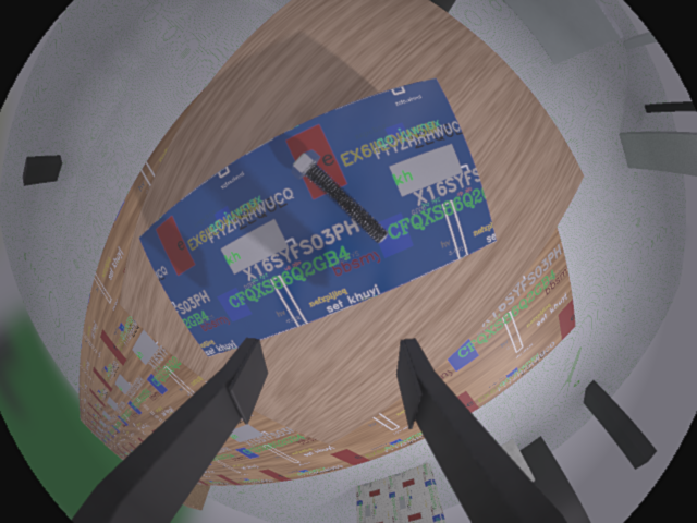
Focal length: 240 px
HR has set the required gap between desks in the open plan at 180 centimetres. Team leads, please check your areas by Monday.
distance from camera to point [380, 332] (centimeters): 21.7
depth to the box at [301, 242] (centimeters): 11.5
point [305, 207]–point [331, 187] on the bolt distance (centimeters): 1.8
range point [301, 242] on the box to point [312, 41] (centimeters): 18.1
